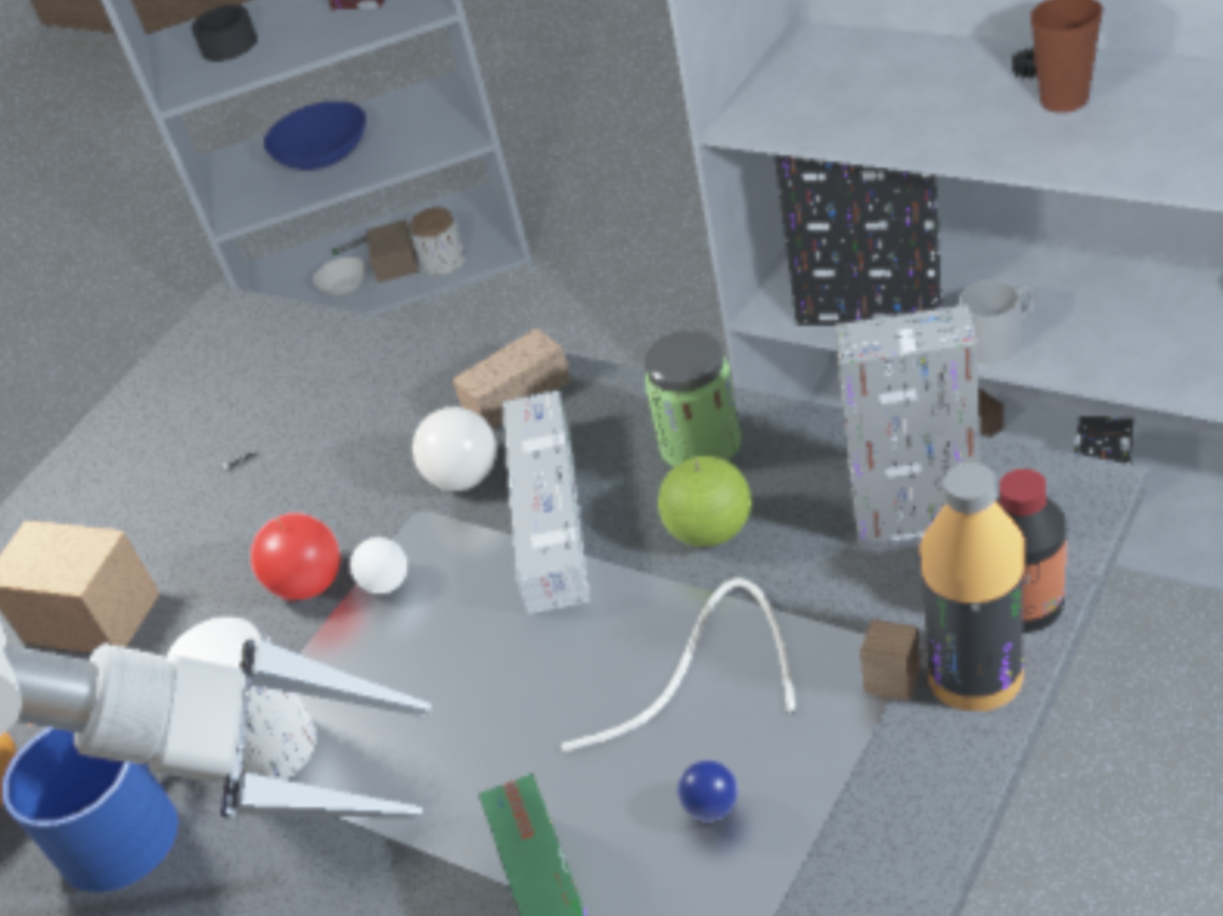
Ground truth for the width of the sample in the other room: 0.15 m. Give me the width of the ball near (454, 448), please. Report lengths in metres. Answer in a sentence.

Width-wise, the ball near (454, 448) comes in at 0.06 m.

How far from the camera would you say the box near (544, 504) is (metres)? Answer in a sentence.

In camera coordinates, the box near (544, 504) has a depth of 1.23 m.

